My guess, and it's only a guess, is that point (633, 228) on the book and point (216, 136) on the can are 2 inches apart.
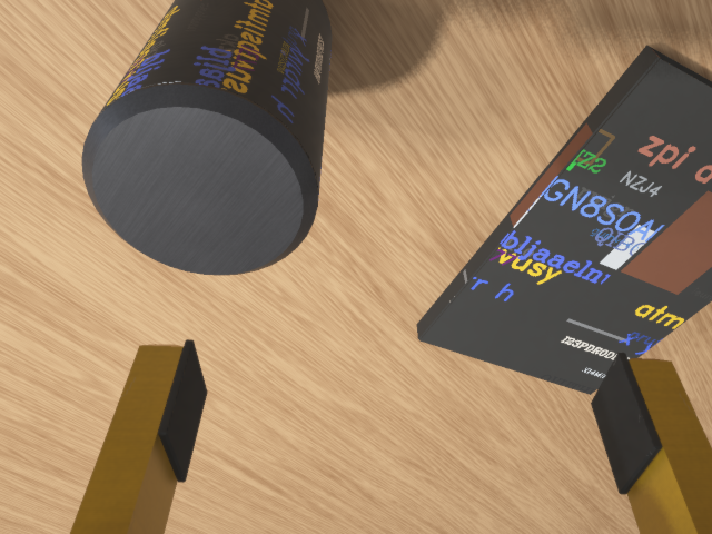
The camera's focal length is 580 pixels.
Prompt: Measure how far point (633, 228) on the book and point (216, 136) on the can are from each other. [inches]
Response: 9.6

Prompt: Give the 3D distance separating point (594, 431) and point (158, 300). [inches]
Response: 14

